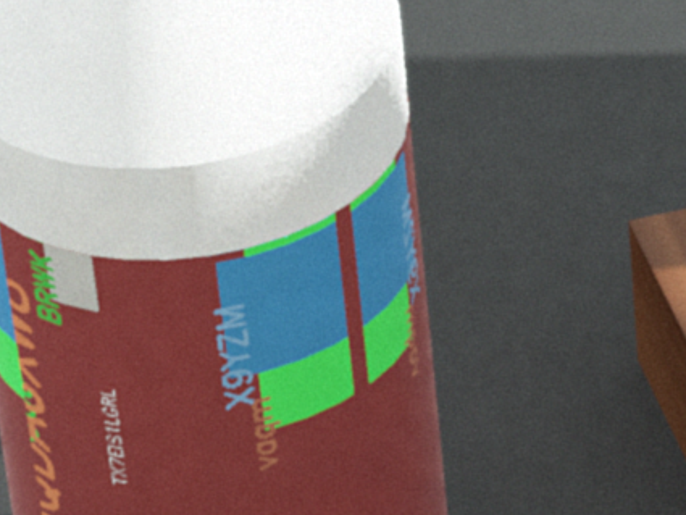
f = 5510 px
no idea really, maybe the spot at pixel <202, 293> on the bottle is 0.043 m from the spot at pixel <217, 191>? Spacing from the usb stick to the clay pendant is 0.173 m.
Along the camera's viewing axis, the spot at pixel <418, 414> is 0.839 m out.
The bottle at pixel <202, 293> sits 0.8 m from the camera.
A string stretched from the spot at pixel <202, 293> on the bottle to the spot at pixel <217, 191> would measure 0.018 m.
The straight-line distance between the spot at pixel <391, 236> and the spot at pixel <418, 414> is 0.035 m.
